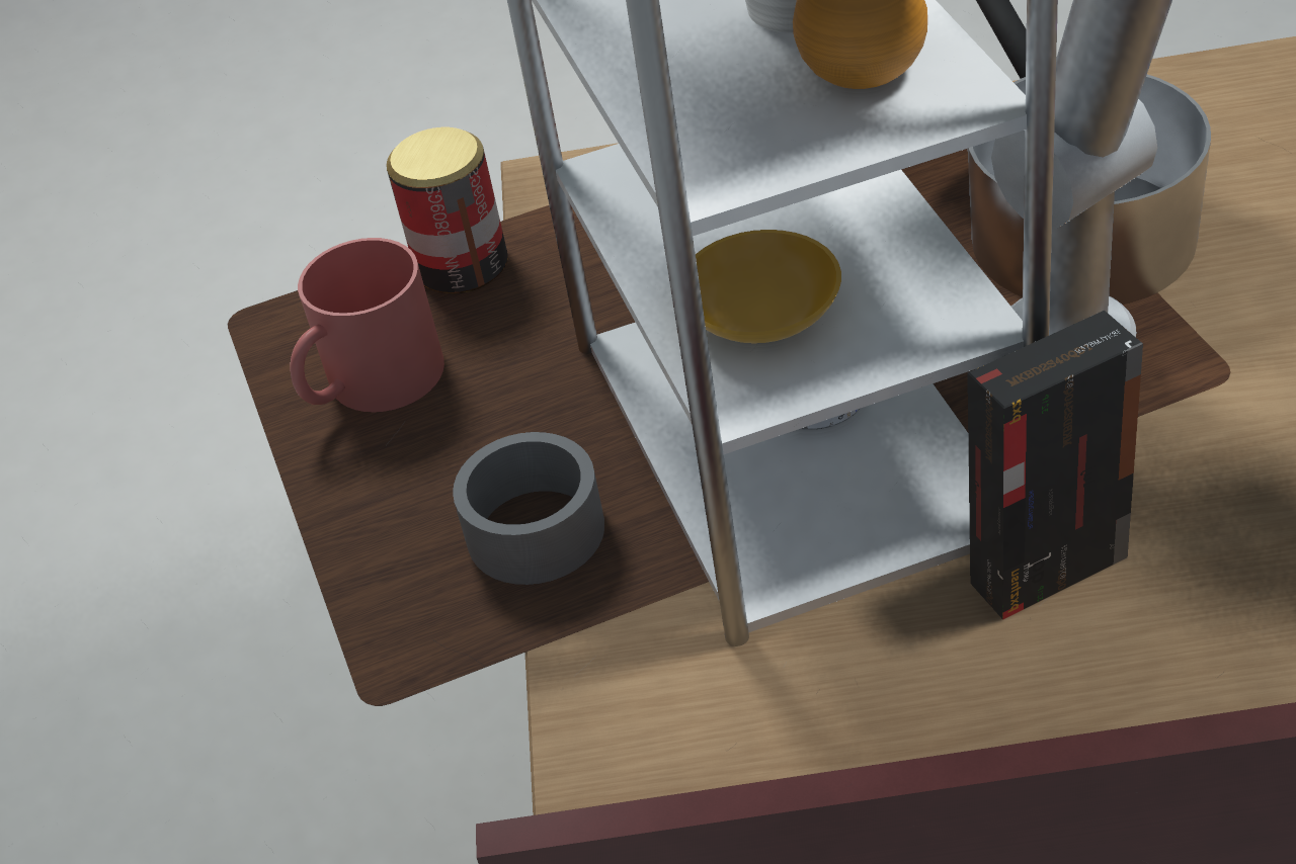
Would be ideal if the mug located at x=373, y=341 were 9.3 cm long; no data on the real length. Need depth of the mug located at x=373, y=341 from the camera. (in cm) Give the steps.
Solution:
Real size ≈ 12.6 cm
Endpoints: (367, 238), (367, 411)
Size in pixels = 411 - 238 = 173 px
Focal length ≈ 1870 px
Distance from the camera = focal length · real size / size in pixels = 1870 · 12.6 / 173 = 136.2 cm
